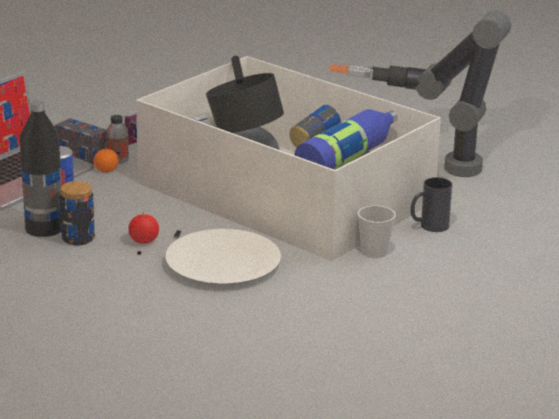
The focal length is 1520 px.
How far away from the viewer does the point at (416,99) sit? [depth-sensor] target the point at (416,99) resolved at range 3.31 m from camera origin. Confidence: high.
Depth: 3.31 m.
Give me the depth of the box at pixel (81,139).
2.97 m from the camera.
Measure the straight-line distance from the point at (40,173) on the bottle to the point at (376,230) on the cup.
0.59 m
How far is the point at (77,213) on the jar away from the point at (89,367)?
0.4 m
